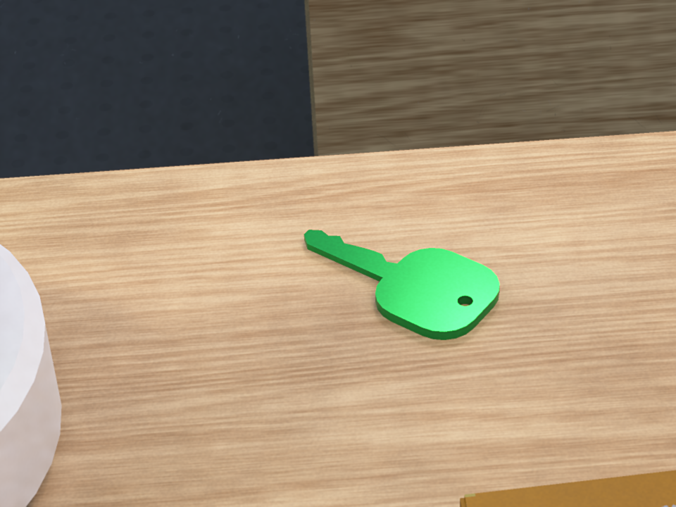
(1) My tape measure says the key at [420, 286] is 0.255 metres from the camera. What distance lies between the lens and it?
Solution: 0.255 metres
